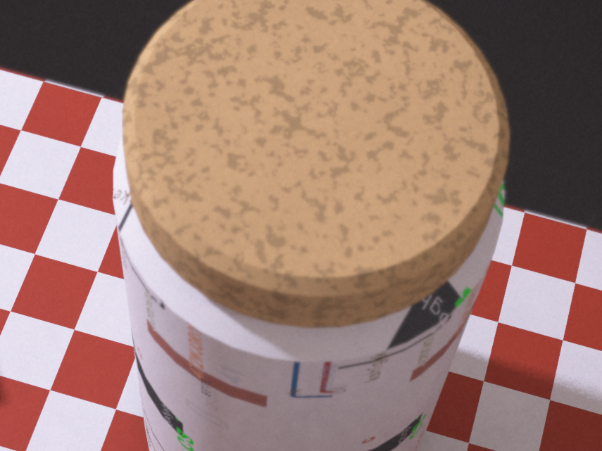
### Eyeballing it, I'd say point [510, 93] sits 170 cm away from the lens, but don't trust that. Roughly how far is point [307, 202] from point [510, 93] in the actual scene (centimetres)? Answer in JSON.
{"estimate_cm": 126.4}

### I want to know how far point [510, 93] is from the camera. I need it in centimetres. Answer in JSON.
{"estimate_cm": 143.9}

